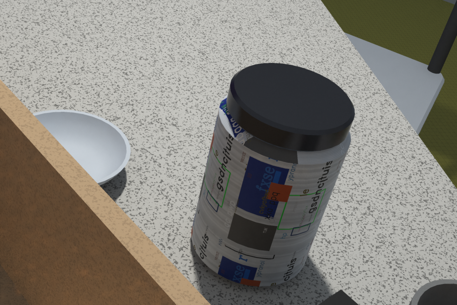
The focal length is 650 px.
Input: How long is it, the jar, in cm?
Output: 14.4 cm.
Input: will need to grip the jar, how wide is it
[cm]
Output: 7.9 cm.
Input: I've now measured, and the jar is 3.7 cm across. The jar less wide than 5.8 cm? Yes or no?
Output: Yes.
